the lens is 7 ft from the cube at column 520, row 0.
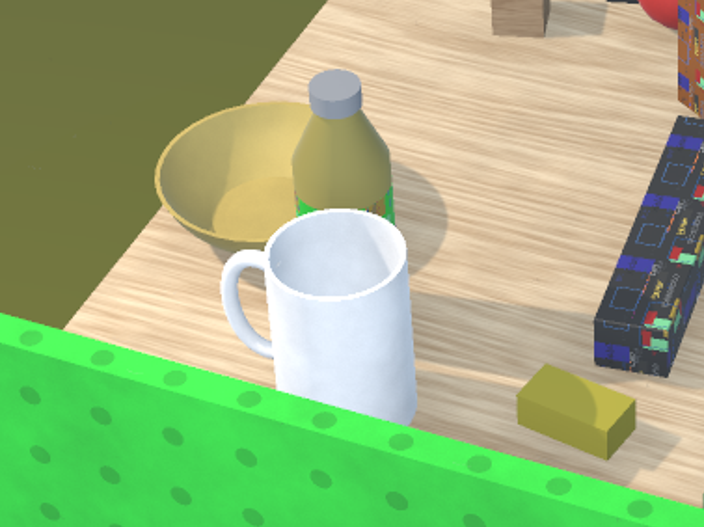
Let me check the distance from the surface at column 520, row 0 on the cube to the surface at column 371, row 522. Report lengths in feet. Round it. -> It comes to 2 ft.
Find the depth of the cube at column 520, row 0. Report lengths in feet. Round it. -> 7 ft.
